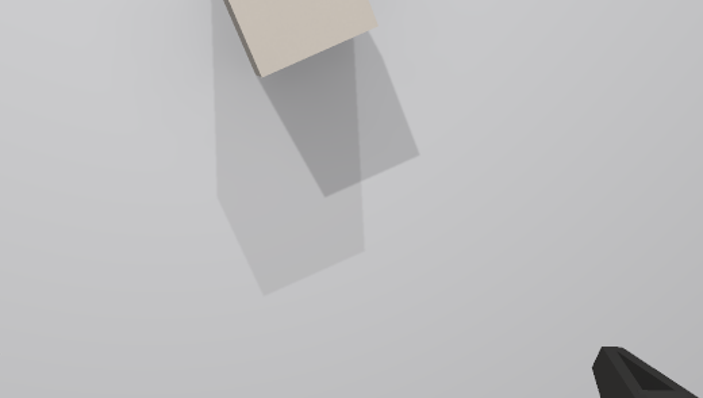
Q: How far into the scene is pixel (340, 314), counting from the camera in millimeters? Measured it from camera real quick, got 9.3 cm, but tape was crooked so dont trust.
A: around 202 millimeters
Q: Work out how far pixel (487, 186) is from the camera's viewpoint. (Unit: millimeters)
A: around 203 millimeters
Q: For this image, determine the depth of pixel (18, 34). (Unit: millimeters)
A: around 167 millimeters
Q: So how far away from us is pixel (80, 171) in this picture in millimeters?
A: around 178 millimeters
